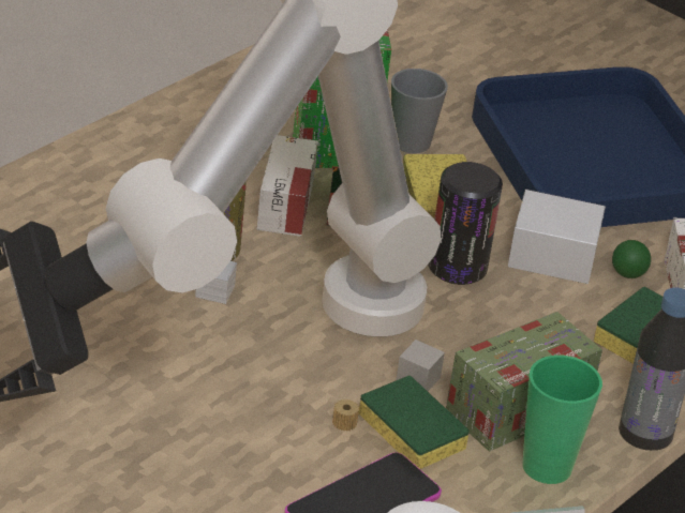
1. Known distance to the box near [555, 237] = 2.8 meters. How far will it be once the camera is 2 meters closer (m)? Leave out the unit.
0.8
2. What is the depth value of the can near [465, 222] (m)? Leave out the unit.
2.74
